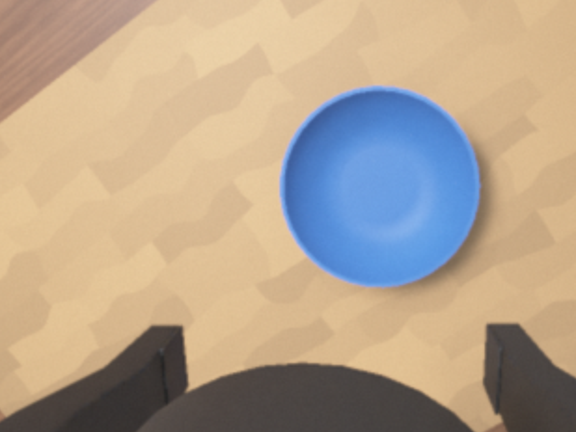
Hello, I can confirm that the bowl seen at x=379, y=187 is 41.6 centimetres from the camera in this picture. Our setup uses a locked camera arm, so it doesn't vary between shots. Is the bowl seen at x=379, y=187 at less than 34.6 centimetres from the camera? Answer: No.
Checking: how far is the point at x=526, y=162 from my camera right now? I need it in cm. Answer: About 40.2 centimetres.
